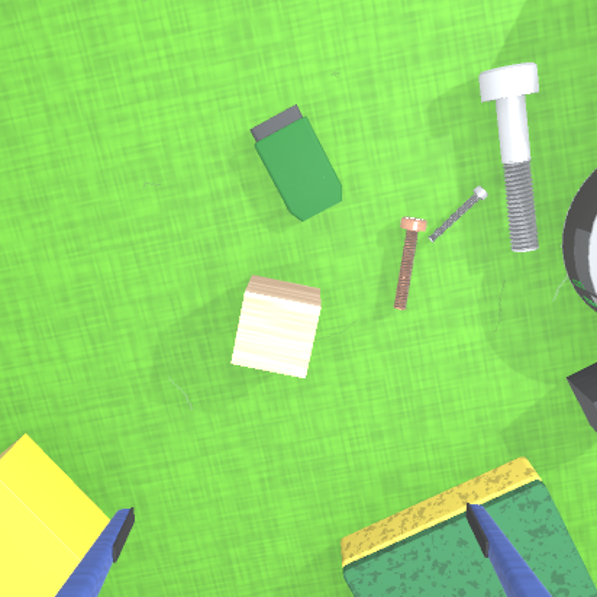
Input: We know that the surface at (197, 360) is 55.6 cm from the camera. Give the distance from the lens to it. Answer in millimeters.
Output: 556 mm
